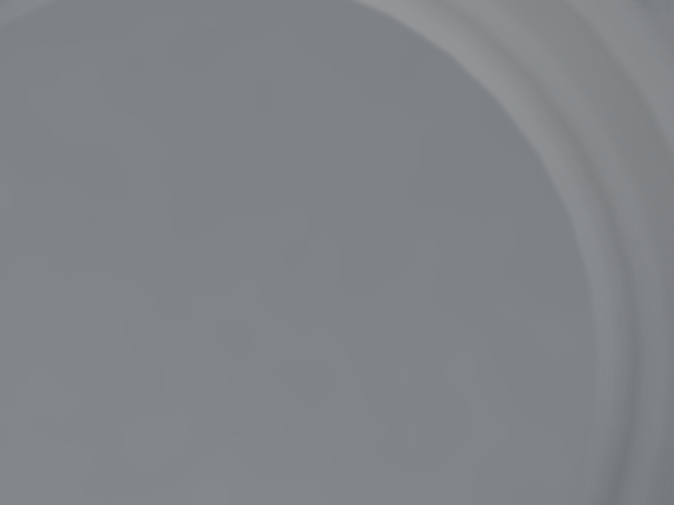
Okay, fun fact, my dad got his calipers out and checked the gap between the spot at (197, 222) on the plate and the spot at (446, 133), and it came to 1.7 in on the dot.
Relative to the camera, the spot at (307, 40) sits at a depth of 8.6 in.
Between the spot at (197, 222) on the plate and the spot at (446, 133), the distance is 1.7 in.
